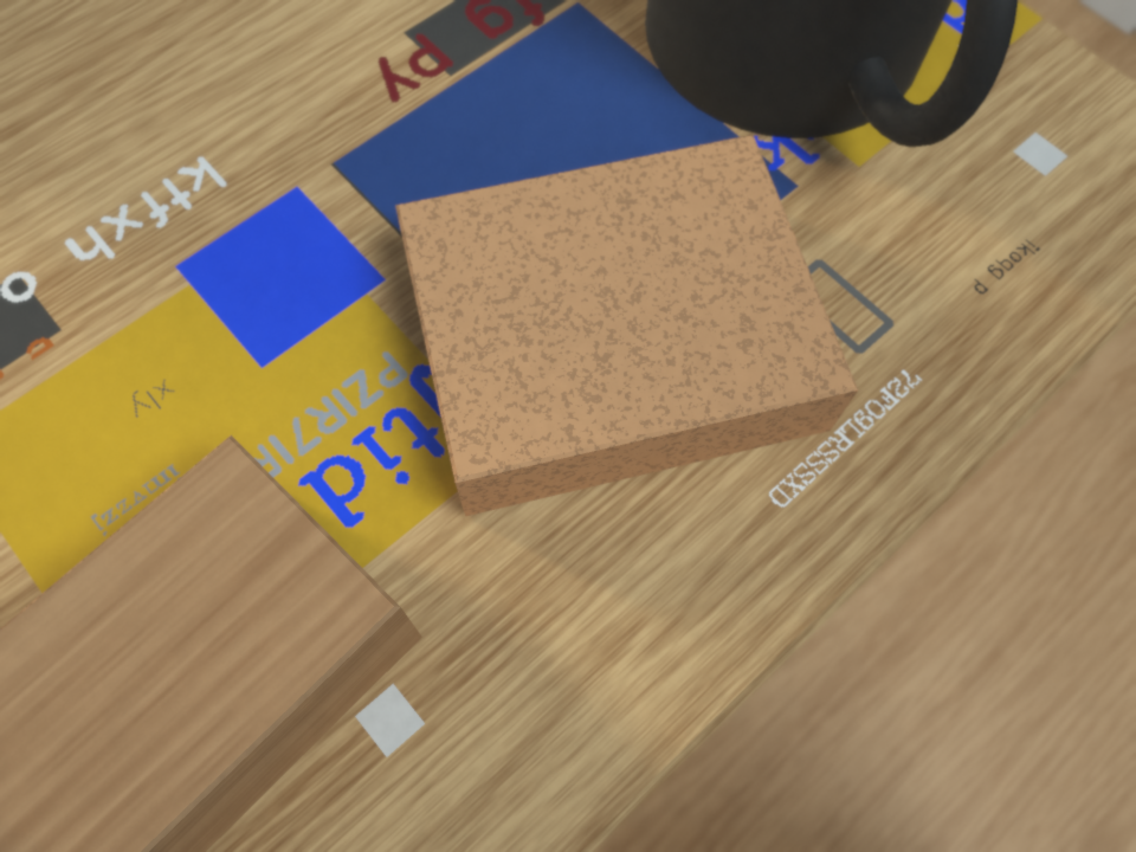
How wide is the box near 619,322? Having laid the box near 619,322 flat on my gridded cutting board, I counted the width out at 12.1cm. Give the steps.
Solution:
Physical size = 12.1 cm (your figure)
There's nothing to calculate: the width is 12.1 cm.
